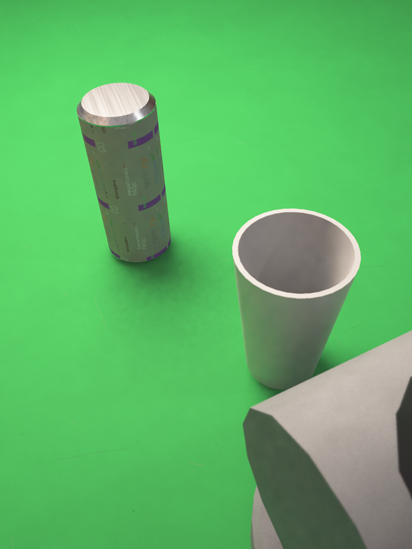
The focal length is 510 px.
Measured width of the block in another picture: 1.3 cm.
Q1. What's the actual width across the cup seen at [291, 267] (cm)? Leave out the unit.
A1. 6.3

